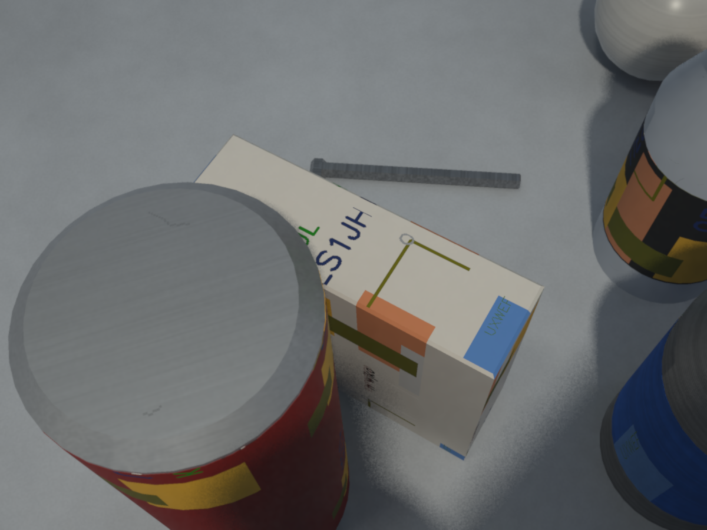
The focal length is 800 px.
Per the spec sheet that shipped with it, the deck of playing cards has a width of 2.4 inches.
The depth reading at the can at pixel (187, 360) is 5 inches.
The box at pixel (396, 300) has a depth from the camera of 7.6 inches.
